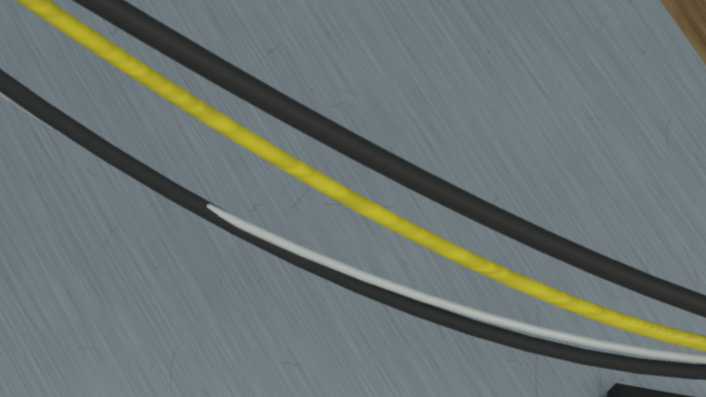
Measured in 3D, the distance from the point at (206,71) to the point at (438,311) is 17 centimeters.
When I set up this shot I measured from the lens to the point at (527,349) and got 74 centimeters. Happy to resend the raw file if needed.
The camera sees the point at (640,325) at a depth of 72 centimeters.
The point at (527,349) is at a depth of 74 centimeters.
